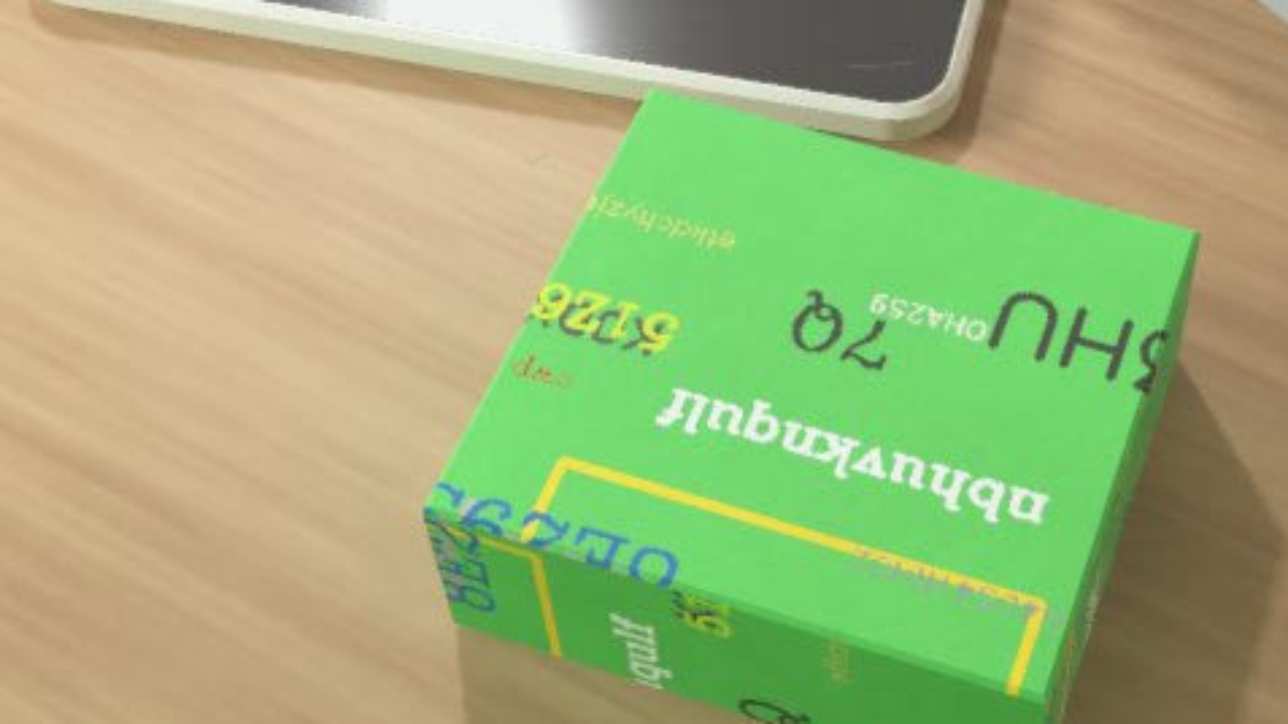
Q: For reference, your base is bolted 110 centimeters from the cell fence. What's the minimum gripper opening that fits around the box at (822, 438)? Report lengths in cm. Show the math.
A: Distance ≈ 29.5 cm
Edges: (520, 329), (1122, 522)
Size in the image = √((1122 - 520)² + (522 - 329)²) = 632 px
Focal length ≈ 2290 px
True size = distance · size in the image / focal length = 29.5 · 632 / 2290 = 8.1 cm
